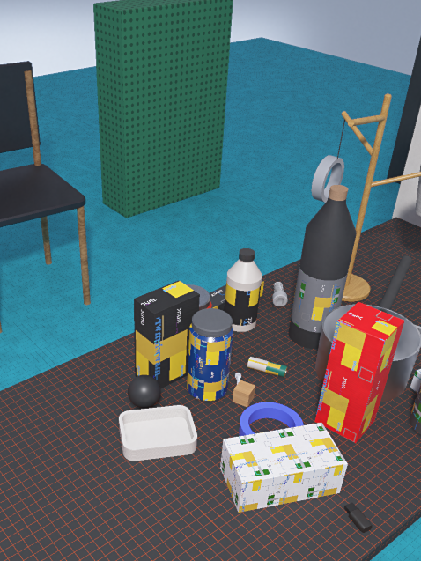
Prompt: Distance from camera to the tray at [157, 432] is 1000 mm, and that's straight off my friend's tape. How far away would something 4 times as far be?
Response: 4000 mm

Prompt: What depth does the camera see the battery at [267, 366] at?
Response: 1140 mm

